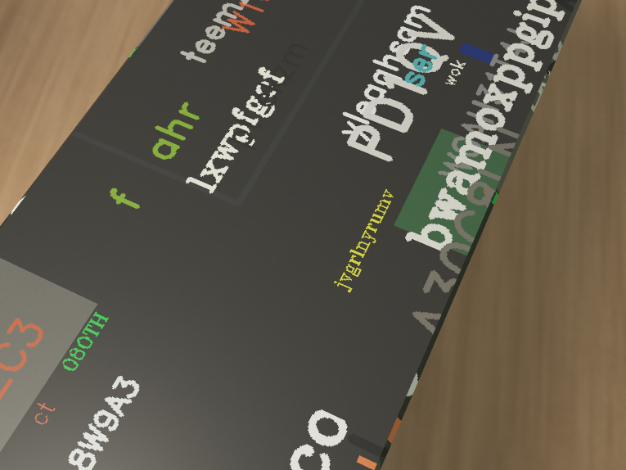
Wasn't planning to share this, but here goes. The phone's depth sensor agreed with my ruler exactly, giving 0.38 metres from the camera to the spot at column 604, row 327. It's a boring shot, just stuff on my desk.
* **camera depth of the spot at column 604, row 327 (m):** 0.38
